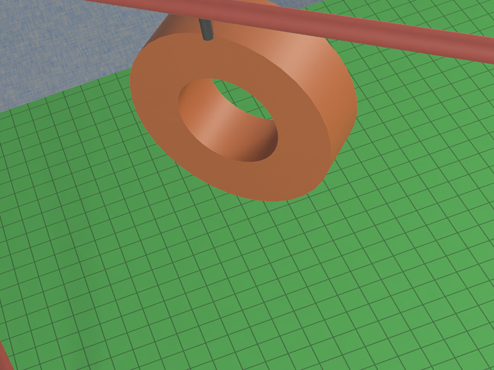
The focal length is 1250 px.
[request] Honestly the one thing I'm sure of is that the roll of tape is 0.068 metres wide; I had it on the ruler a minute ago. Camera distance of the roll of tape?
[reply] Depth: 0.39 metres.
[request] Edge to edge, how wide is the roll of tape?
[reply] 0.068 metres
